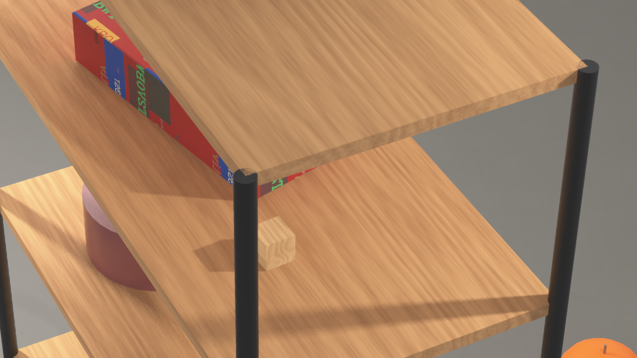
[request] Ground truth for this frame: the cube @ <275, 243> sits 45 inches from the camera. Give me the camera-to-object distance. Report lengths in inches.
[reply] That's 45 inches.
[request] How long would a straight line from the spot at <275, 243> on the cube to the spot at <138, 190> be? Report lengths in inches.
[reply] I get 4.3 inches.
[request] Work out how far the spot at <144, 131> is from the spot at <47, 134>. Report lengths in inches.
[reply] Straight line: 32.7 inches.
